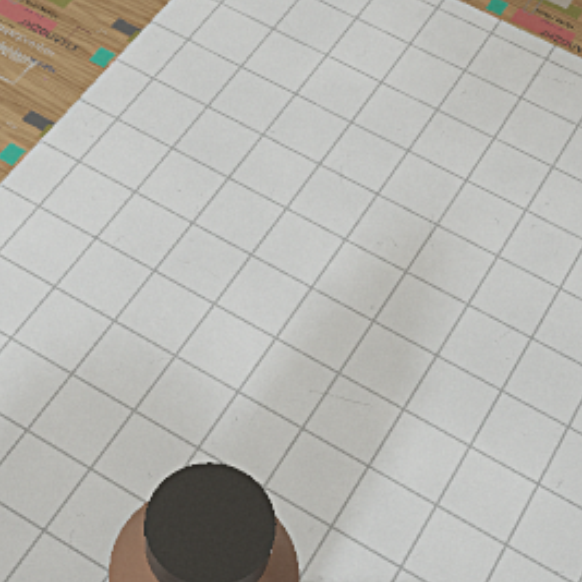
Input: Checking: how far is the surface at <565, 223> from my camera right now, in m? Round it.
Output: 0.45
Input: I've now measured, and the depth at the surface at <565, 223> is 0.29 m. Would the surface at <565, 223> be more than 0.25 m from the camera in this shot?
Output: Yes.
